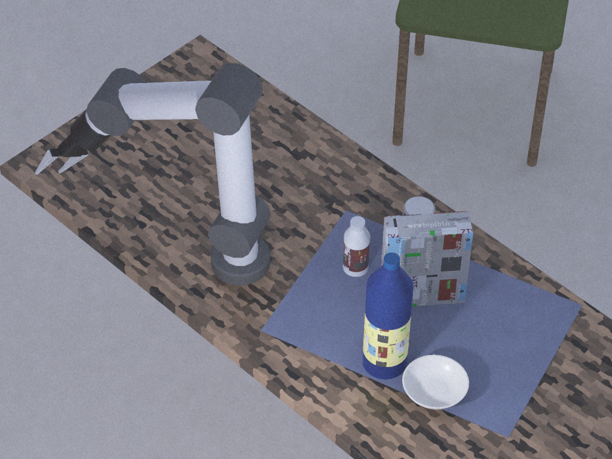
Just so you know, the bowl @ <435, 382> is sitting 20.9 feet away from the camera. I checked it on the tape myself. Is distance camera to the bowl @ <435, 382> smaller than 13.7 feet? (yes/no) no
